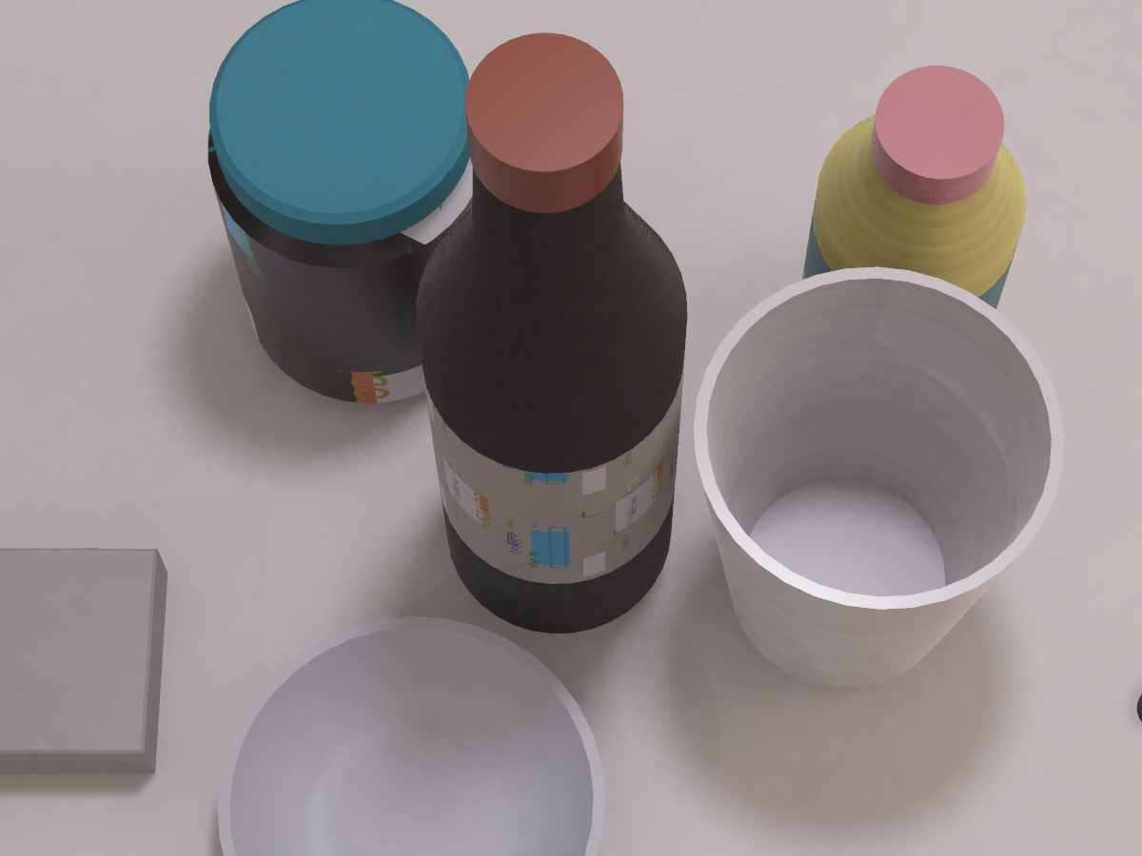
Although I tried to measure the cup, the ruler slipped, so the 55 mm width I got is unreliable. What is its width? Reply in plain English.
Edge to edge, the cup spans 99 mm.
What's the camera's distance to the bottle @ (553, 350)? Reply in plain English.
Relative to the camera, the bottle @ (553, 350) sits at a depth of 573 mm.
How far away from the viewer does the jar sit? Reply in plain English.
The distance between the lens and the jar is 648 mm.
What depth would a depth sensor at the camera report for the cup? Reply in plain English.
The range from the camera to the cup is 722 mm.
